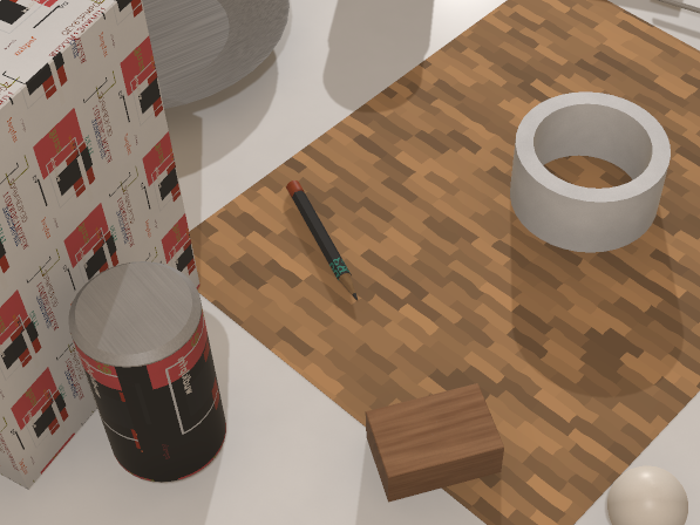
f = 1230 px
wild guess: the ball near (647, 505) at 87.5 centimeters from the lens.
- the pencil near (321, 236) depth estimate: 79.2 centimeters.
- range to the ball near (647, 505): 62.6 centimeters.
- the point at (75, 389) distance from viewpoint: 69.2 centimeters.
